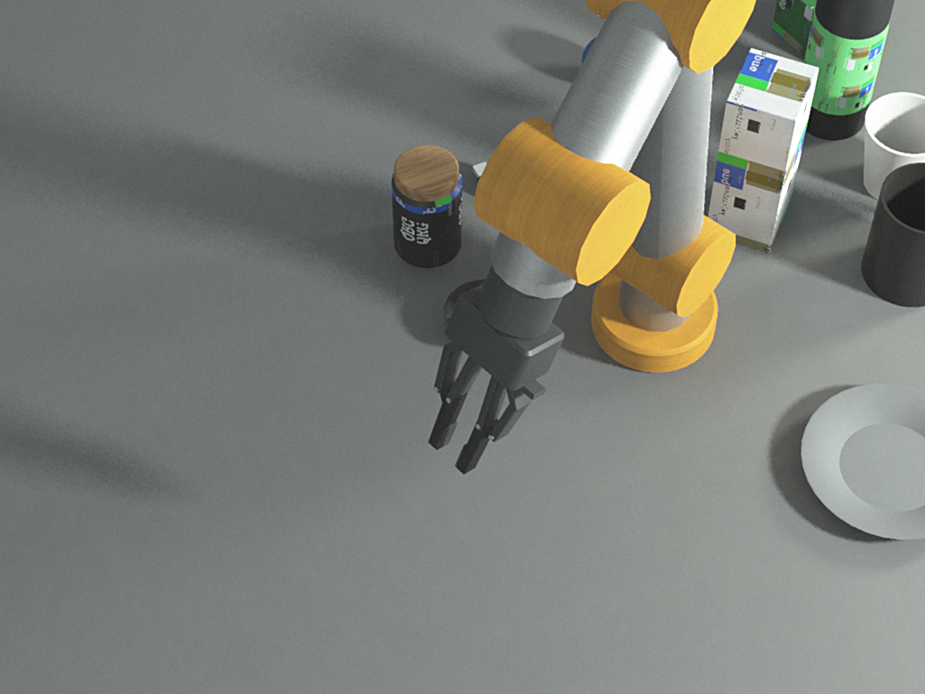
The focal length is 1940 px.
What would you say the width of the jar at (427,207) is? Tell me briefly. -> I'd say 7 centimetres.
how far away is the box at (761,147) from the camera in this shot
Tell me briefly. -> Somewhere near 186 centimetres.
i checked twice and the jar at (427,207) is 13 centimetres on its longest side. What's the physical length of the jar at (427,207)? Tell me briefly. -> It's 13 centimetres long.
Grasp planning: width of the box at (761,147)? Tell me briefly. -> 8 centimetres
